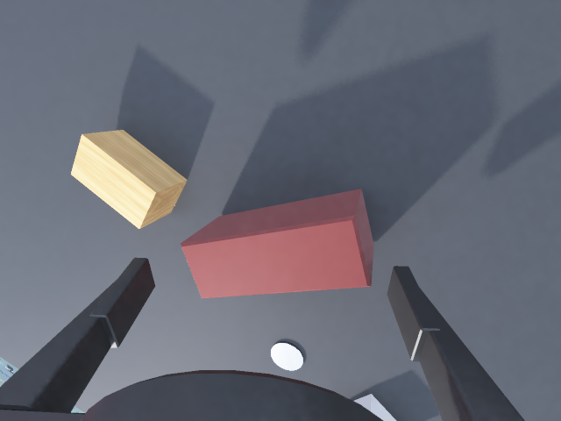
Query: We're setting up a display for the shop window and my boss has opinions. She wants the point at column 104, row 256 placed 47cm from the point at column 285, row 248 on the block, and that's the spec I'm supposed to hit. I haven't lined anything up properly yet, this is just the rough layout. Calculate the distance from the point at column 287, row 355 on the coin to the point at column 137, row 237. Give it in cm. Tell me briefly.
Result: That's roughly 13.2cm.
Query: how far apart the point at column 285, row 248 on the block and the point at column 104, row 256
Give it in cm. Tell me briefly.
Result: It's about 17.1cm.
